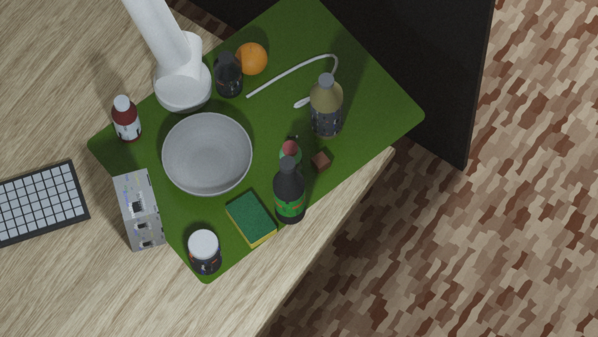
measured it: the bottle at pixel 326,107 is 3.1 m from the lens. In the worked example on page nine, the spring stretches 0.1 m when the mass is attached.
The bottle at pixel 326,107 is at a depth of 3.1 m.
